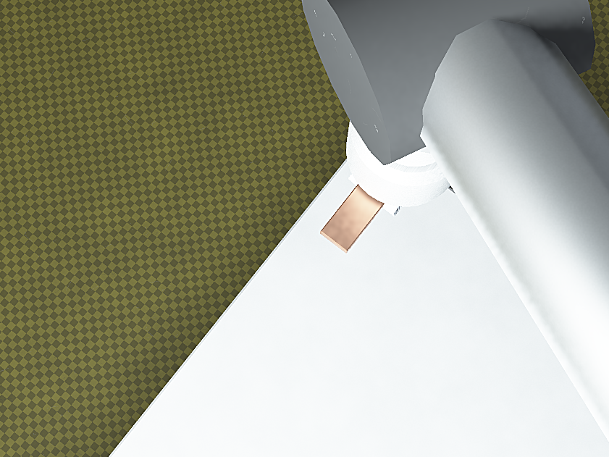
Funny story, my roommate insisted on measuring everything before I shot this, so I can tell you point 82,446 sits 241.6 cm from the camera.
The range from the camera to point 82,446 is 241.6 cm.
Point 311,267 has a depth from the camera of 140 cm.
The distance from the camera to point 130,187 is 252.5 cm.
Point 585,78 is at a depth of 257.3 cm.
